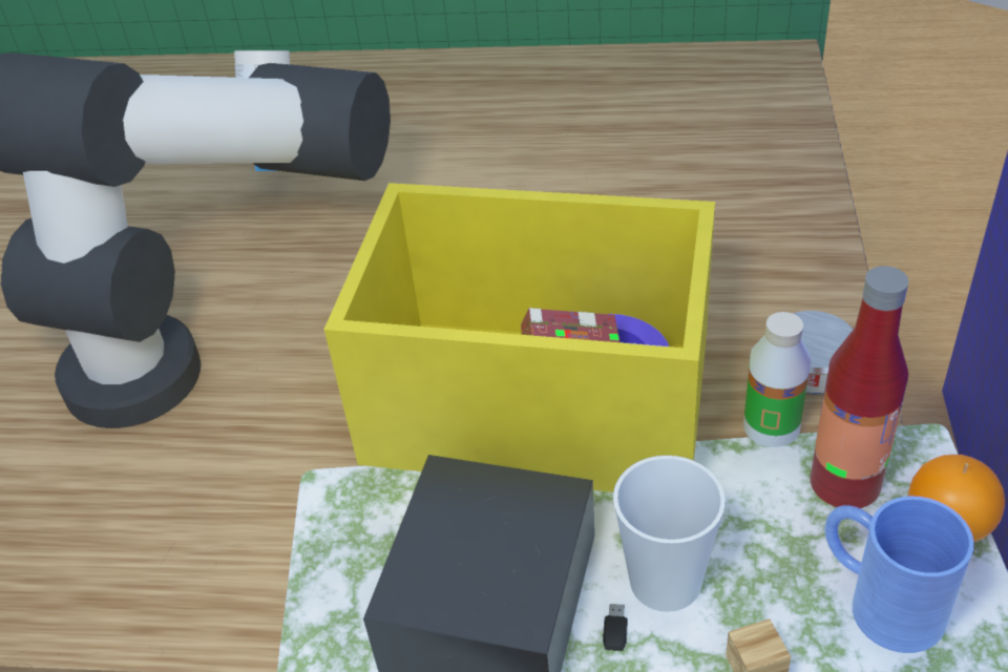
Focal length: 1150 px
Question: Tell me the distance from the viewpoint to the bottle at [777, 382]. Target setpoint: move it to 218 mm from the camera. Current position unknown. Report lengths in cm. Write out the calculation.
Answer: Actual size ~ 4.9 cm
Opposite edges: (748, 376), (806, 382)
Size in pixels = sqrt((806 - 748)**2 + (382 - 376)**2) = 58 px
Distance = focal length * actual size / size in pixels = 1150 * 4.9 / 58 = 97.2 cm
